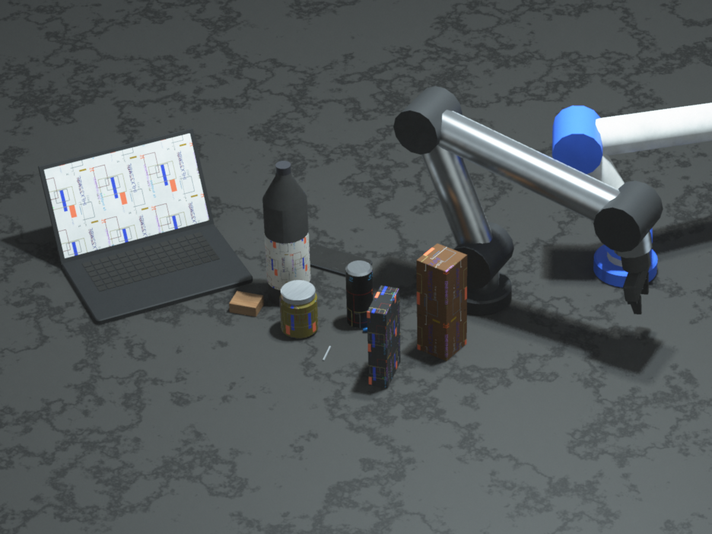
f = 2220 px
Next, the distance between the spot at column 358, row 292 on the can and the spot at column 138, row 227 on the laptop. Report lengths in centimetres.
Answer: A straight line from the spot at column 358, row 292 on the can to the spot at column 138, row 227 on the laptop would be 57 cm long.
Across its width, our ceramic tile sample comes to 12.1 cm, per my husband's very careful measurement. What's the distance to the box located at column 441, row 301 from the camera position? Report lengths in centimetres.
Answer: The distance between the lens and the box located at column 441, row 301 is 424 cm.
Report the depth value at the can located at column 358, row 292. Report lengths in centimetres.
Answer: The z-distance from the camera to the can located at column 358, row 292 is 436 cm.
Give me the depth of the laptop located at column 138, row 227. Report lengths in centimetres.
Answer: The distance from the camera to the laptop located at column 138, row 227 is 466 cm.
